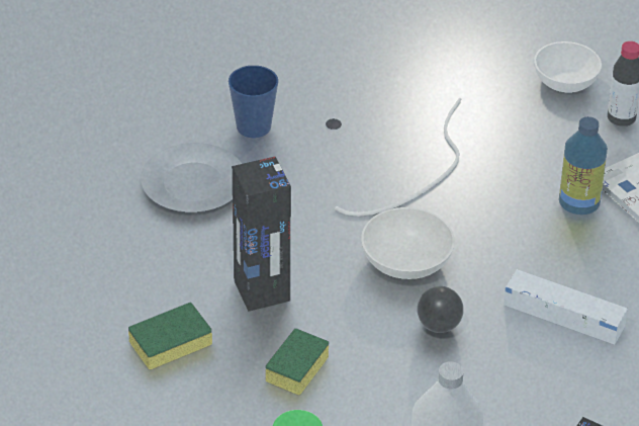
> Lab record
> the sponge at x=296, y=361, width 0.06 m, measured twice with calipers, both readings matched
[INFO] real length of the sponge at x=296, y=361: 0.09 m
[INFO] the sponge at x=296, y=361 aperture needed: 0.06 m
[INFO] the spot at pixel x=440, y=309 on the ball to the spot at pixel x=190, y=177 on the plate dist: 0.48 m
